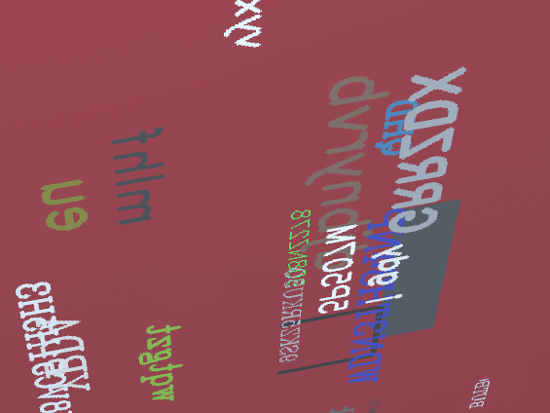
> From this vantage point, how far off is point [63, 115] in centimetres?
About 21.1 centimetres.
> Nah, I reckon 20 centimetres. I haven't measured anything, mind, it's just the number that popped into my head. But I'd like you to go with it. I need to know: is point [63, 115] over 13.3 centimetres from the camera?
Yes.
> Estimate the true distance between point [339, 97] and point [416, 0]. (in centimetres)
About 2 centimetres.
